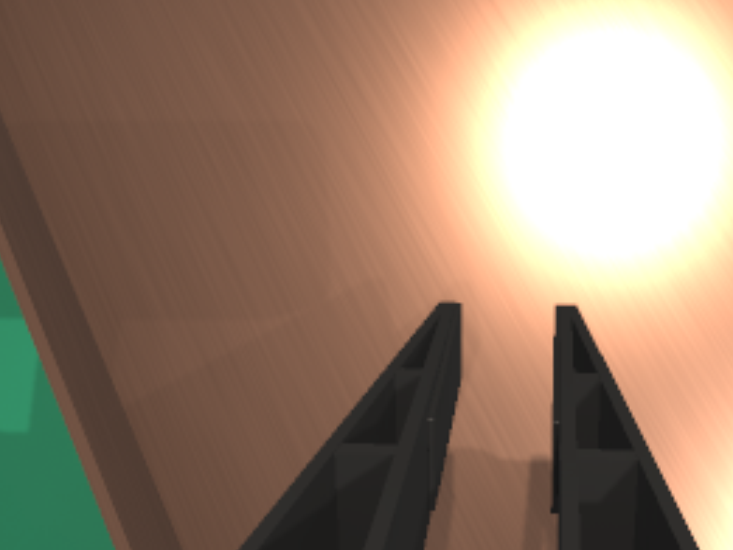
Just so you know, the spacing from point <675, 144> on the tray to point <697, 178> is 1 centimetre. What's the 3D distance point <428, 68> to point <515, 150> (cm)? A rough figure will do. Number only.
3
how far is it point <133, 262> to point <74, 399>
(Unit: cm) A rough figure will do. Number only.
4
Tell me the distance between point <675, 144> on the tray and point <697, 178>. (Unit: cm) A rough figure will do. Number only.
1
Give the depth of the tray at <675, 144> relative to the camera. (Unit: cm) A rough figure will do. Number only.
21
